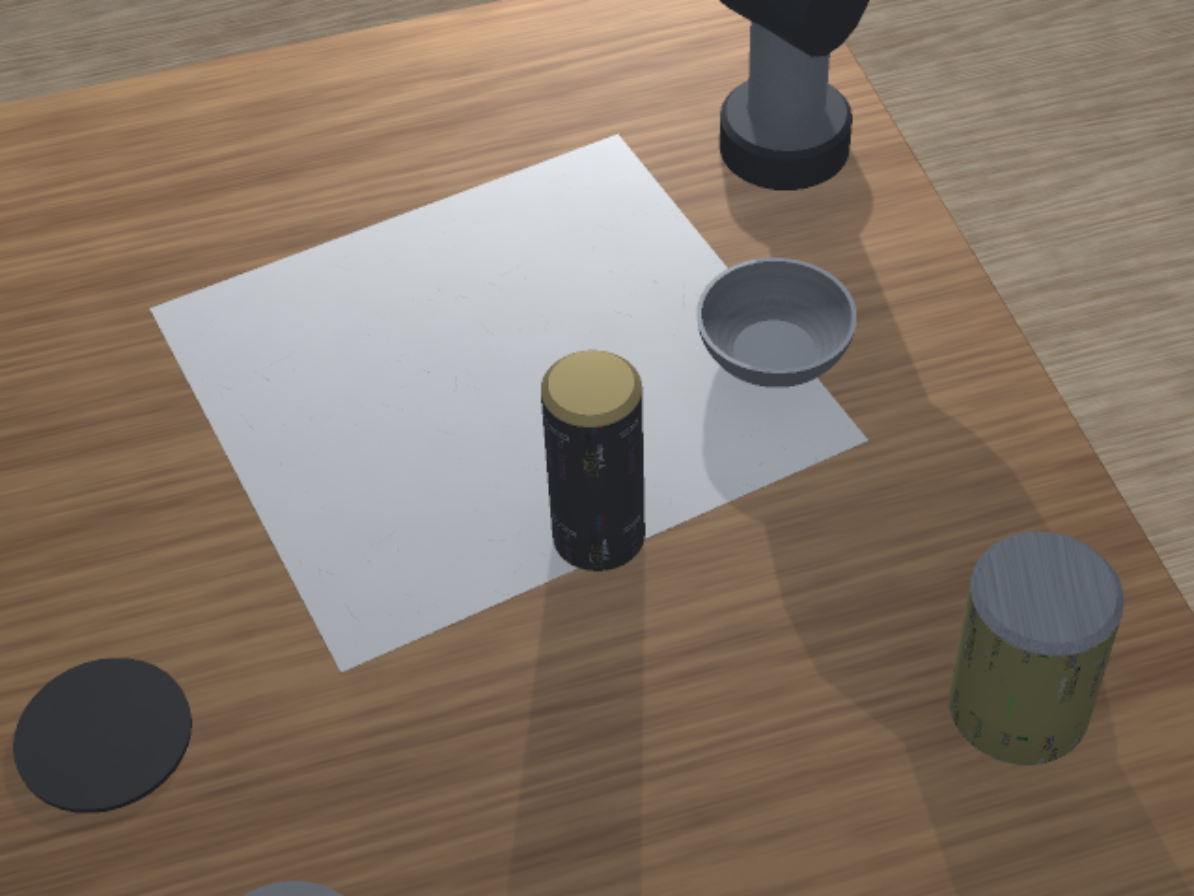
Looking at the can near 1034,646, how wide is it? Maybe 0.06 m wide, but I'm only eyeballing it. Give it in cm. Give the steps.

Depth: about 95.5 cm
Edges: (962, 634), (1106, 663)
Size in pixels = sqrt((1106 - 962)^2 + (663 - 634)^2) = 147 px
Focal length: about 1940 px
Physical size = depth * size in pixels / focal length = 95.5 * 147 / 1940 = 7.2 cm
